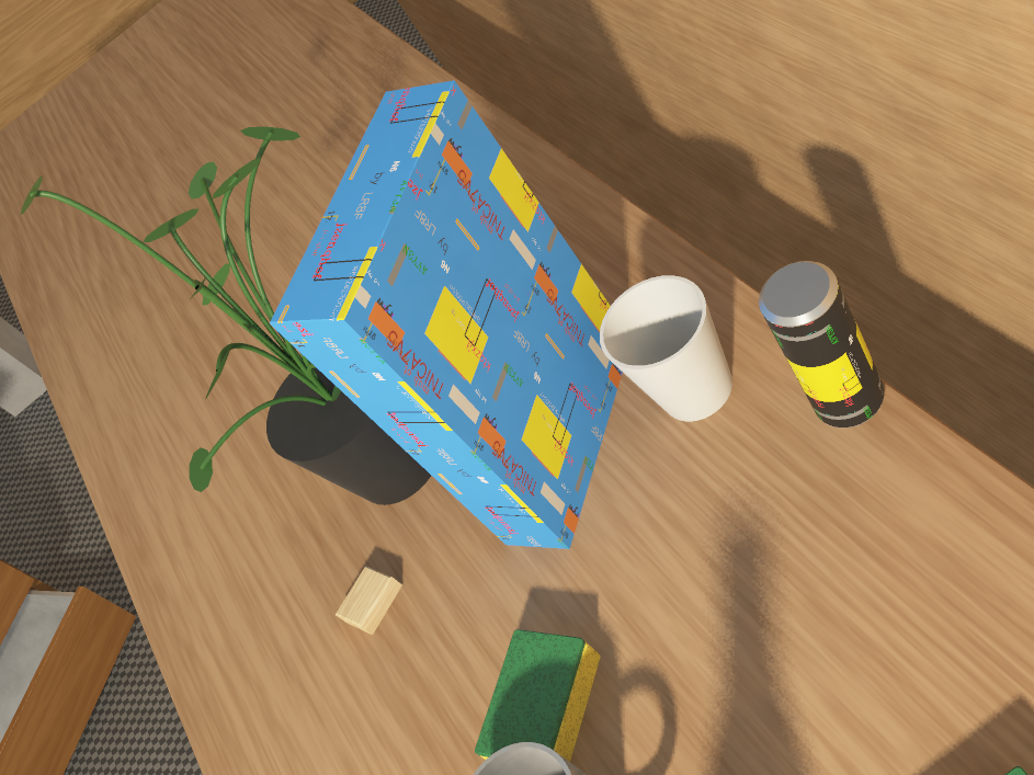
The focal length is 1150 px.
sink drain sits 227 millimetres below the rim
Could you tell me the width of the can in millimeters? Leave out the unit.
50
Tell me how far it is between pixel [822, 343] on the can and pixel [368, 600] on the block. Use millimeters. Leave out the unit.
410
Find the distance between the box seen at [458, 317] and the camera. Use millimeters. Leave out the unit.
750
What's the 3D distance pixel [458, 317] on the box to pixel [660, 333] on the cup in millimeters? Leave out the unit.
201
